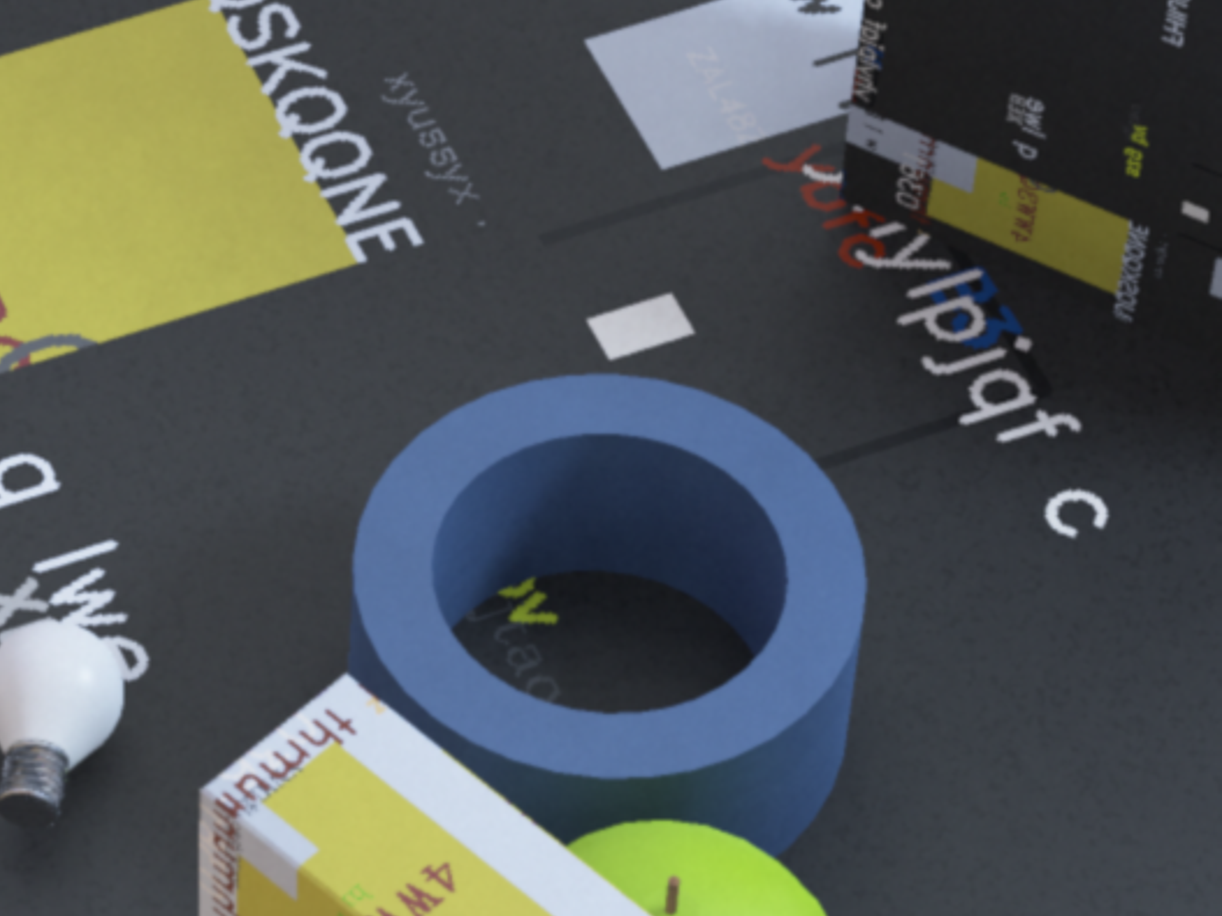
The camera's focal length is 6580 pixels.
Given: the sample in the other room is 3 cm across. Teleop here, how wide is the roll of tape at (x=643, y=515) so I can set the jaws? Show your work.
Distance ≈ 139.3 cm
Edges: (353, 597), (860, 625)
Apparent size = sqrt((860 - 353)^2 + (625 - 597)^2) = 508 px
Real size = distance * apparent size / focal length = 139.3 * 508 / 6580 = 10.8 cm
